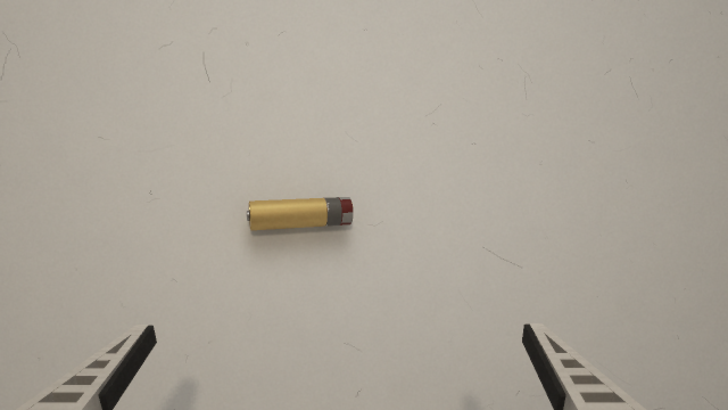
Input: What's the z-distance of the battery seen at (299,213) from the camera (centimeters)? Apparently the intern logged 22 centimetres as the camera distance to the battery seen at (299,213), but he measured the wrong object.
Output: Seen from the camera, the battery seen at (299,213) lies at a depth of 22.6cm.
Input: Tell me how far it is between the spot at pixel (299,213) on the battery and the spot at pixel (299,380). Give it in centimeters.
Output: The distance from the spot at pixel (299,213) on the battery to the spot at pixel (299,380) is 7.8cm.
